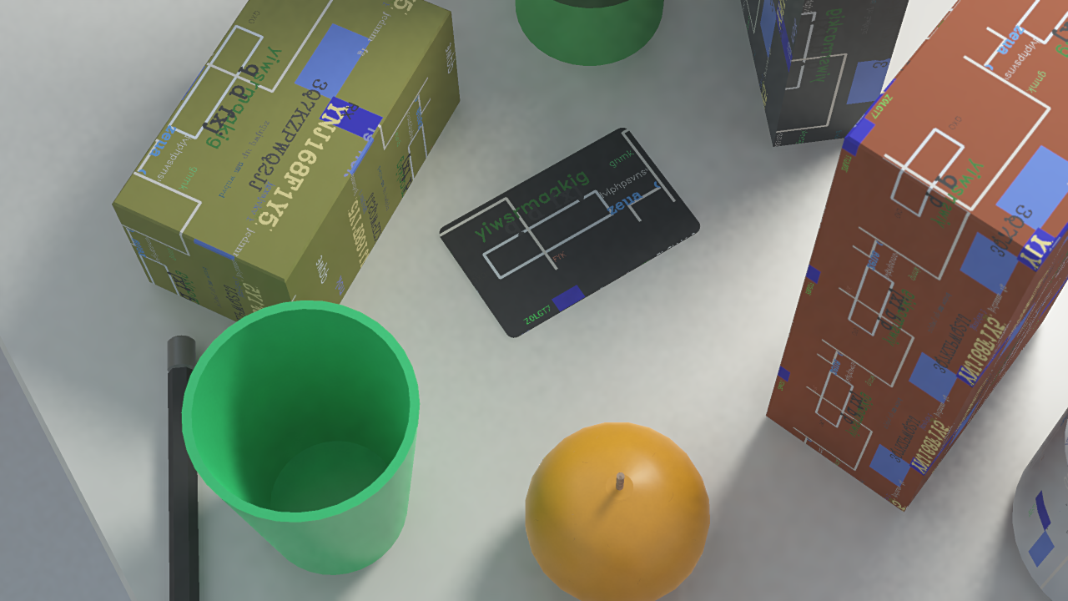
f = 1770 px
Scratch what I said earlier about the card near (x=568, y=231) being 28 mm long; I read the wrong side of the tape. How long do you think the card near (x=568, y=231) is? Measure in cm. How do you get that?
Distance ~ 67.0 cm
Edges: (473, 285), (663, 175)
Span in the image = sqrt((663 - 473)**2 + (285 - 175)**2) = 220 px
Physical span = distance * span in the image / focal length = 67.0 * 220 / 1770 = 8.3 cm
